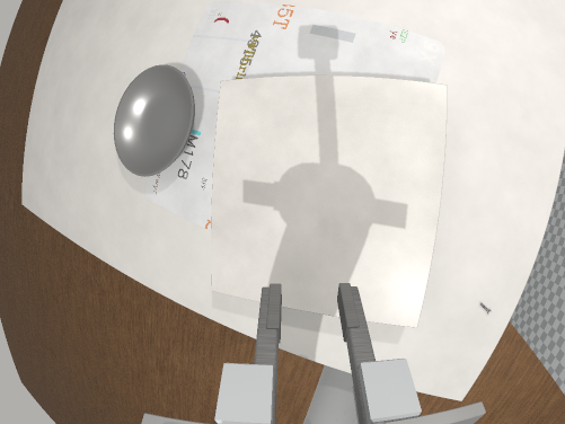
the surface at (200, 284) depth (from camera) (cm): 35.4
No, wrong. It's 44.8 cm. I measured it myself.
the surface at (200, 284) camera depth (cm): 44.8
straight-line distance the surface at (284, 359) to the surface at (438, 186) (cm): 149.7
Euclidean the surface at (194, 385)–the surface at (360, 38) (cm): 217.2
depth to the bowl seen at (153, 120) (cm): 44
